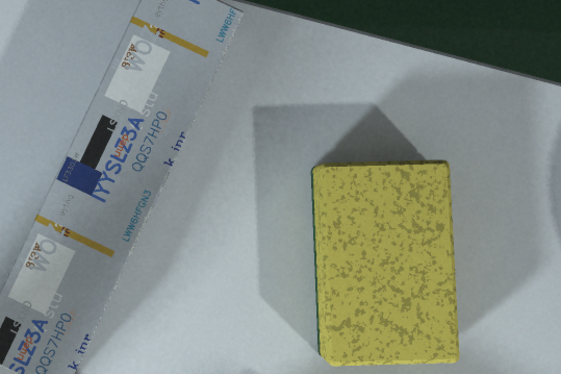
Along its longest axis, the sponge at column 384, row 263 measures 0.092 metres.
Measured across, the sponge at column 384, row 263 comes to 0.063 metres.
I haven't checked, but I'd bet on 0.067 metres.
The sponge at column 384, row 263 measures 0.063 metres across.
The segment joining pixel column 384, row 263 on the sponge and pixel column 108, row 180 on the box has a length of 0.132 metres.
